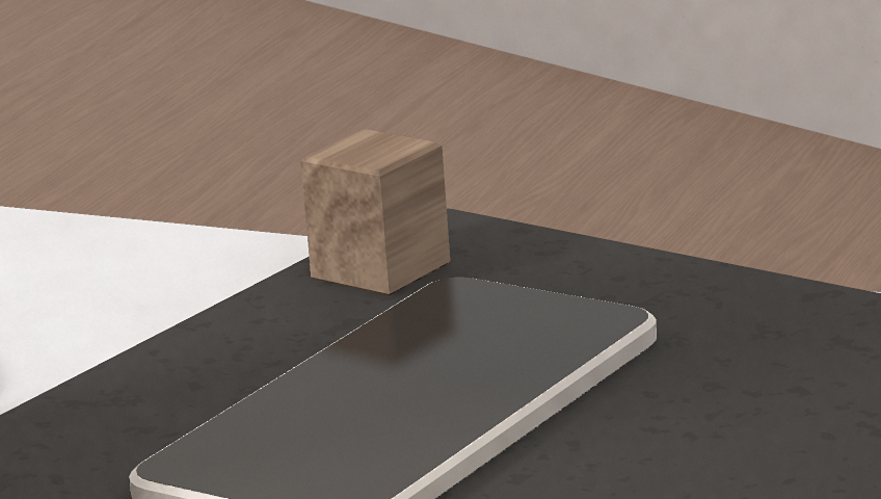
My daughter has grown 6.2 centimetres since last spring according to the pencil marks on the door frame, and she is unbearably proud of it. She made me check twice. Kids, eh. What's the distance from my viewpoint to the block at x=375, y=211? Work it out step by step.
True size: about 4.2 cm
Endpoints: (305, 217), (445, 207)
Size in the image = sqrt((445 - 305)^2 + (217 - 207)^2) = 140 px
Focal length: about 3470 px
Distance from the camera = focal length * true size / size in the image = 3470 * 4.2 / 140 = 104.1 cm
